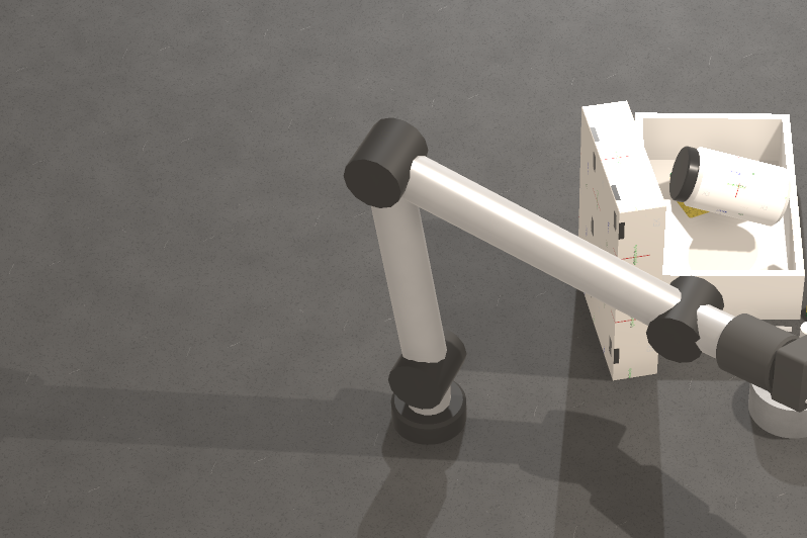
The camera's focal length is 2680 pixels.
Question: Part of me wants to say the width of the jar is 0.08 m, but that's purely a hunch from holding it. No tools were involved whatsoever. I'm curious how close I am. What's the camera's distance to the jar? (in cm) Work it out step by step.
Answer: Actual span ~ 7.5 cm
Endpoints: (723, 215), (737, 156)
Span in the image = sqrt((737 - 723)**2 + (215 - 156)**2) = 61 px
Distance = focal length * actual span / span in the image = 2680 * 7.5 / 61 = 329.5 cm
